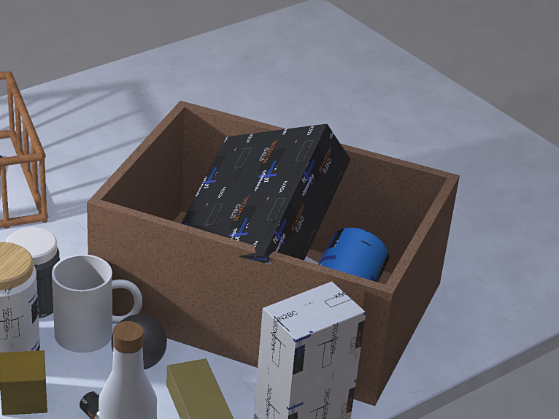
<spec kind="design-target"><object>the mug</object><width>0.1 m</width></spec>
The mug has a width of 0.11 m.
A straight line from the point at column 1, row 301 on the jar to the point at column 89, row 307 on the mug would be 0.11 m long.
